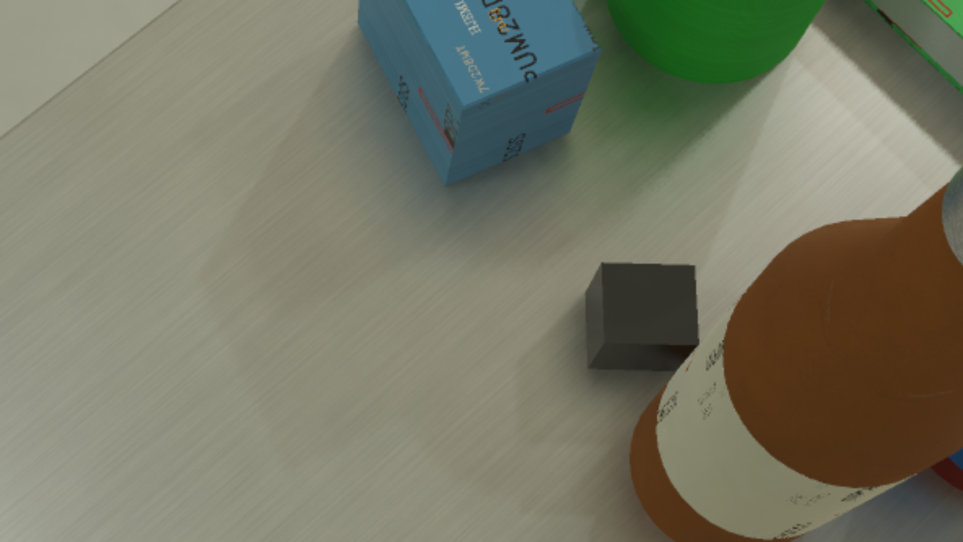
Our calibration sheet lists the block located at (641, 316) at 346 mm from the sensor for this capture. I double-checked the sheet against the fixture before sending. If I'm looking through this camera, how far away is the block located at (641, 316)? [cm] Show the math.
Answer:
Distance from the camera = 34.6 cm (from the question)
So the depth is 34.6 cm.
